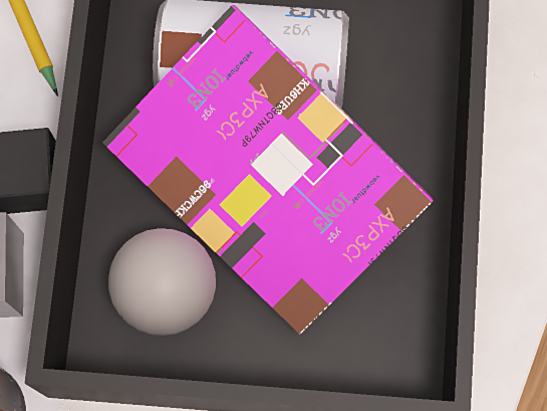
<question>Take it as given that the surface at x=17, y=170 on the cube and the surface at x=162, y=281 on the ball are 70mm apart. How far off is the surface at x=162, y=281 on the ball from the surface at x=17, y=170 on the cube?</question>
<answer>70mm</answer>
